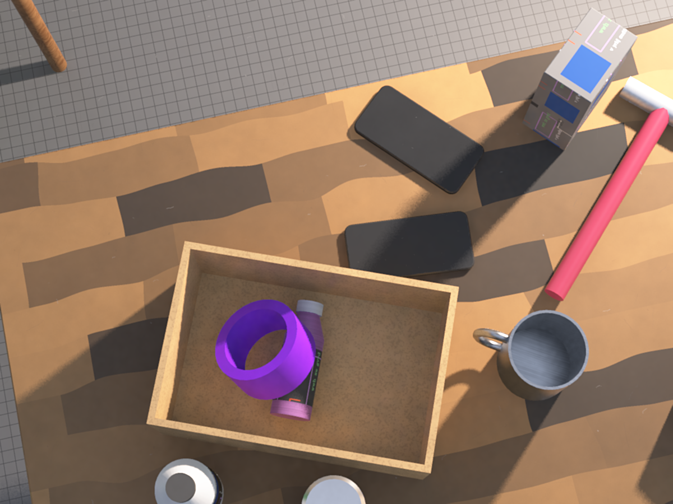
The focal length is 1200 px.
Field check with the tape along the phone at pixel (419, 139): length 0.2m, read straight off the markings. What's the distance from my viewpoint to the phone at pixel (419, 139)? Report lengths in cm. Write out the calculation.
Actual span: about 20.0 cm, as given
Edge pixels: (367, 105), (470, 173)
Span in pixels = sqrt((470 - 367)^2 + (173 - 105)^2) = 123 px
Depth = focal length * actual span / span in pixels = 1200 * 20.0 / 123 = 195.1 cm
